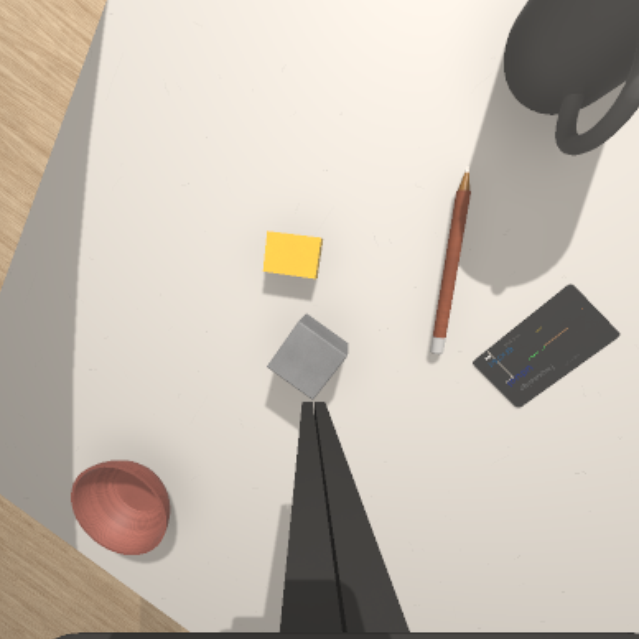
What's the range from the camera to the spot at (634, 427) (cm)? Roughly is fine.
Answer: 28 cm
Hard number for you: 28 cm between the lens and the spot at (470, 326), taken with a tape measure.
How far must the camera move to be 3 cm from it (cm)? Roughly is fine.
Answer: 25 cm
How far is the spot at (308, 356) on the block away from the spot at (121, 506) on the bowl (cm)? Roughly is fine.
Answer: 28 cm
